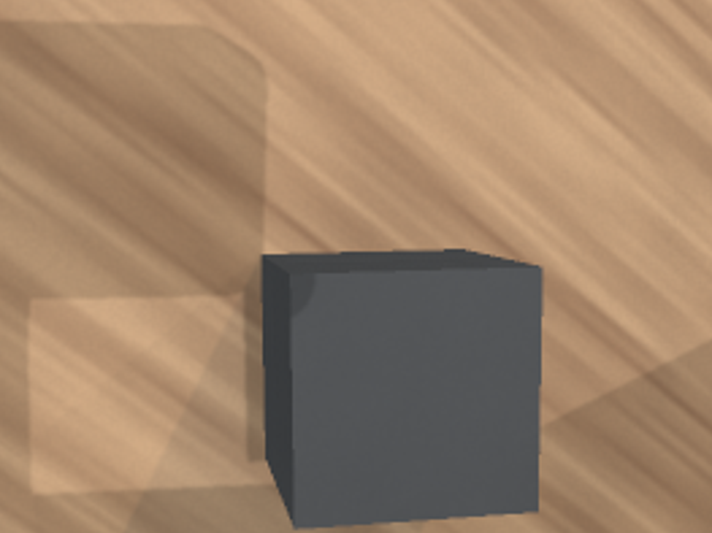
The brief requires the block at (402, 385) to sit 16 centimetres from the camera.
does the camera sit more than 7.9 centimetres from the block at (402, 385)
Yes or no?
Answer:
yes
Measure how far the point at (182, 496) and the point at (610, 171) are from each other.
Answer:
Taking depth into account, the point at (182, 496) and the point at (610, 171) are 8.9 centimetres apart.
